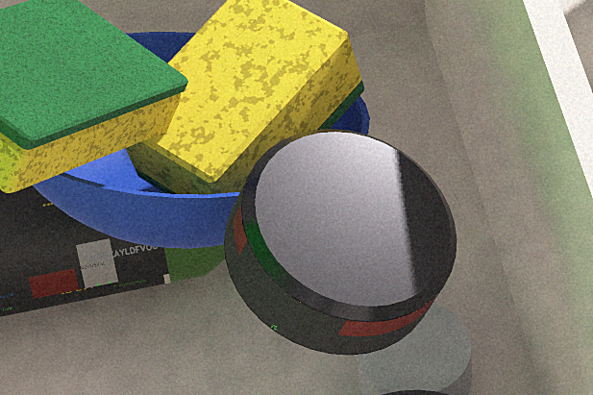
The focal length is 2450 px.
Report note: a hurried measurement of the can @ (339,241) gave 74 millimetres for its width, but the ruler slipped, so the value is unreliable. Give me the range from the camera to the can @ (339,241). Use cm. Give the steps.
True size ≈ 8.3 cm
Opposite edges: (242, 187), (435, 297)
Size in pixels = √((435 - 242)² + (297 - 187)²) = 222 px
Distance = focal length × true size / size in pixels = 2450 × 8.3 / 222 = 91.6 cm
